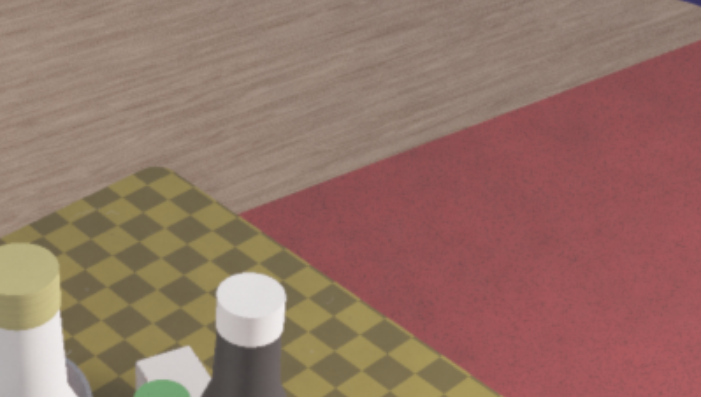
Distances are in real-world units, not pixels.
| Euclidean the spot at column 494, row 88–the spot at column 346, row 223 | 1.665 metres. |
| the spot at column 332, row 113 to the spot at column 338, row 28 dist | 0.314 metres. |
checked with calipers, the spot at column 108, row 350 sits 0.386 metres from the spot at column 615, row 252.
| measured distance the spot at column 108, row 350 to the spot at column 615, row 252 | 0.386 metres. |
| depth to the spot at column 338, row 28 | 2.788 metres. |
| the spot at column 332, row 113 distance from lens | 2.535 metres. |
